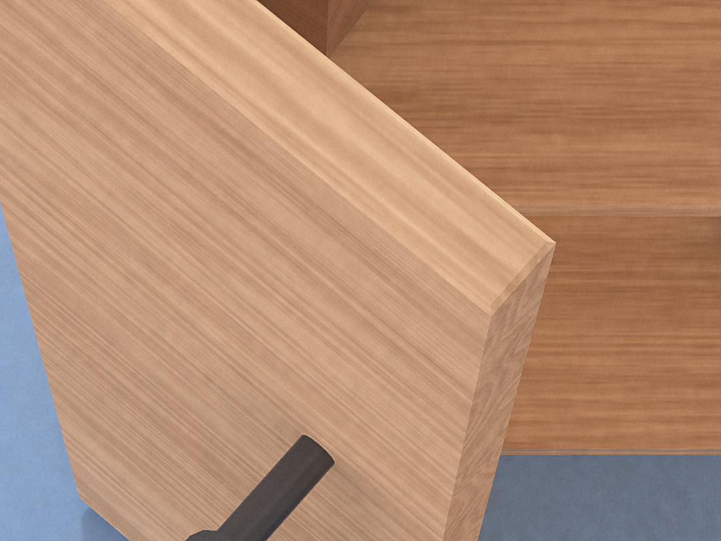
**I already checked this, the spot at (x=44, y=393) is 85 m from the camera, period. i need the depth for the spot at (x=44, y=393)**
I think there's been a mix-up: it looks like 85 cm, not 85 m.

